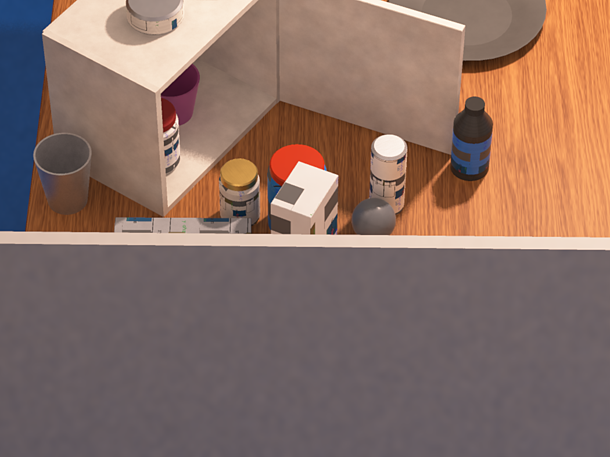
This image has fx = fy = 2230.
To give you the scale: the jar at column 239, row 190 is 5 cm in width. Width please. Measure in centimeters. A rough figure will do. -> 5 cm
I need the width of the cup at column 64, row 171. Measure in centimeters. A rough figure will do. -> 7 cm
